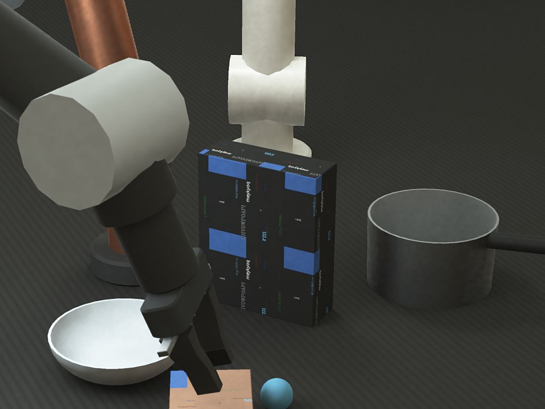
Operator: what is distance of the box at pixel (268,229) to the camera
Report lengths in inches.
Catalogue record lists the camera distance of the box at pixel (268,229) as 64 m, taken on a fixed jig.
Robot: I think there's been a mix-up: it looks like 64 in, not 64 m.
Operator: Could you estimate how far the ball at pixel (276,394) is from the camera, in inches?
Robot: 57.4 in
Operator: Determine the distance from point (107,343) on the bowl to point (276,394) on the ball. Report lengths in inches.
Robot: 9.8 in
